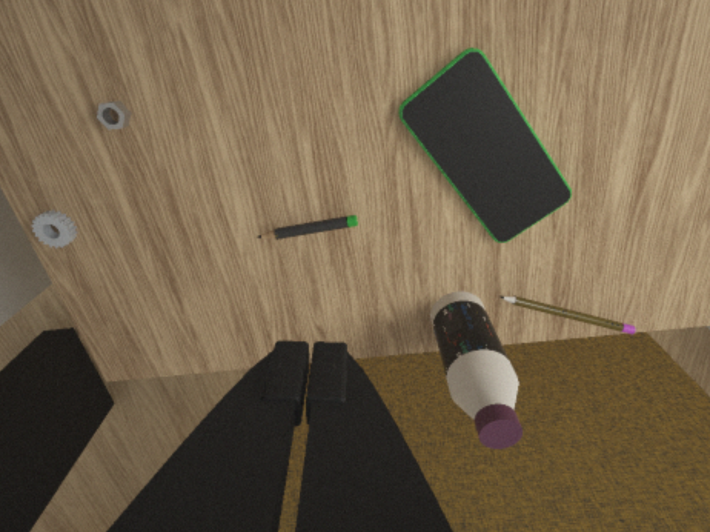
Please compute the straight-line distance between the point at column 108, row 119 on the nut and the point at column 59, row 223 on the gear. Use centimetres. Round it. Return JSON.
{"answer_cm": 11}

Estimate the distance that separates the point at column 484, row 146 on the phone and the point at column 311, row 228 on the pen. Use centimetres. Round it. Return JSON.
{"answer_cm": 16}

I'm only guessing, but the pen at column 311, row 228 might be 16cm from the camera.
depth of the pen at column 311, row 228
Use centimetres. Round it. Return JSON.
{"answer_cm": 35}

